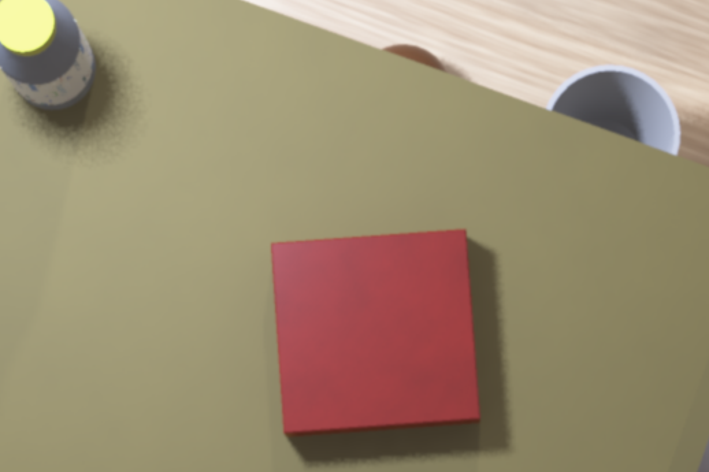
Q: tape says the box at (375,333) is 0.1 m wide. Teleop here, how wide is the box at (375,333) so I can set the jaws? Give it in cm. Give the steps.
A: Real span ≈ 10.0 cm (as stated)
There's nothing to calculate: the width is 10.0 cm.
